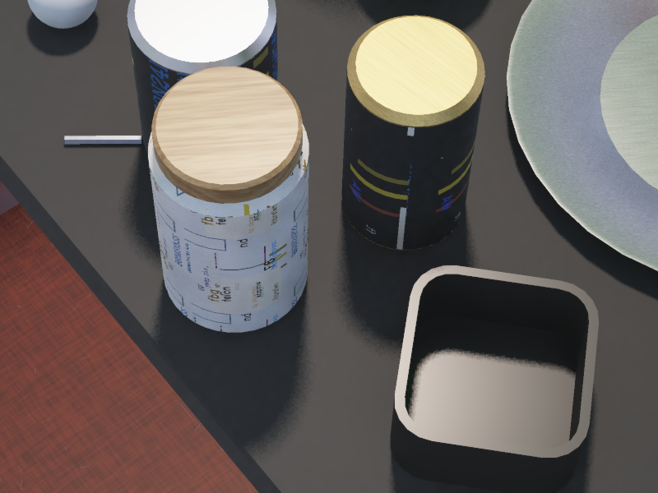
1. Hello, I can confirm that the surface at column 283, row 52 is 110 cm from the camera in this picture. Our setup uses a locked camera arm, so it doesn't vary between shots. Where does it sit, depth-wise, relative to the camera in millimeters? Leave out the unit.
1100
